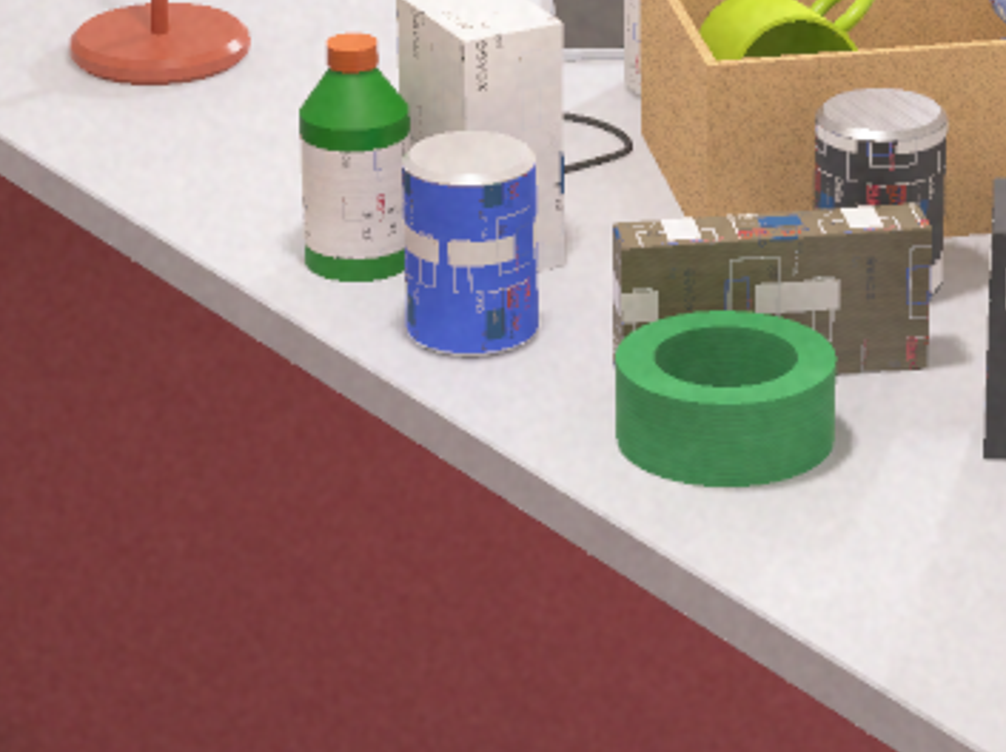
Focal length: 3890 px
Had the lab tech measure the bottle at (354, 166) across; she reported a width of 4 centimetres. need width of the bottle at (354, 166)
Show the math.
True size: about 4.0 cm, as given
Answer: 4.0 cm
